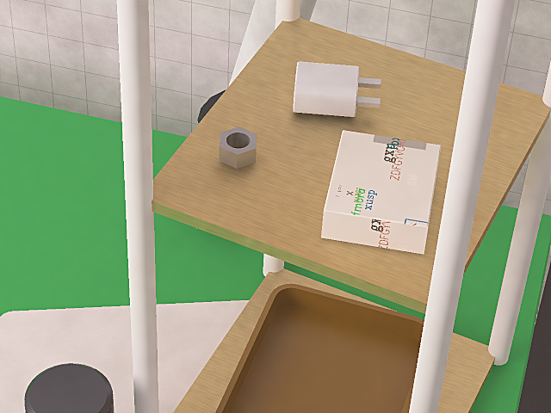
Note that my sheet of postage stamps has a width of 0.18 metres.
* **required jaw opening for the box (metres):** 0.069
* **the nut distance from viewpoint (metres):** 1.01
